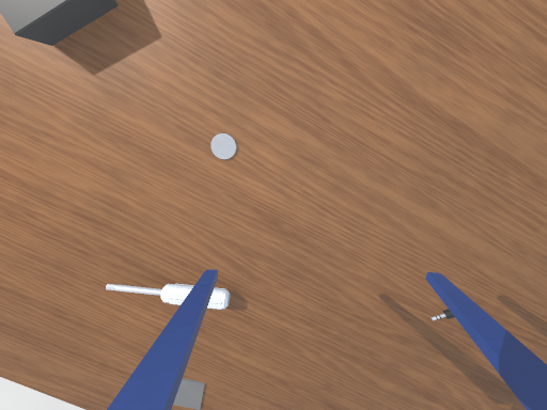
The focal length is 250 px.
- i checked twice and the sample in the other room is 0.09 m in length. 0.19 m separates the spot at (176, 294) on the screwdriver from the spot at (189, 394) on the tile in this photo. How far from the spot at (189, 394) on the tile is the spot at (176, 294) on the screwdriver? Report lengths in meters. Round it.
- 0.19 m
